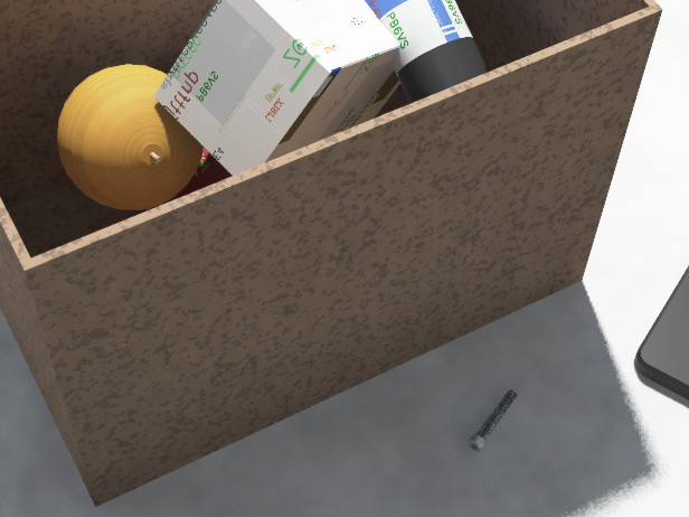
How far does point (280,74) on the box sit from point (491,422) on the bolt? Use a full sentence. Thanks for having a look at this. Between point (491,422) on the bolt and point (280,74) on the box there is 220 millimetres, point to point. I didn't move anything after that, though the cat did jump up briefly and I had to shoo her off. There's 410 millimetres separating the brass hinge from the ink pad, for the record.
The 3D distance between point (491,422) on the bolt and point (280,74) on the box comes to 220 millimetres.
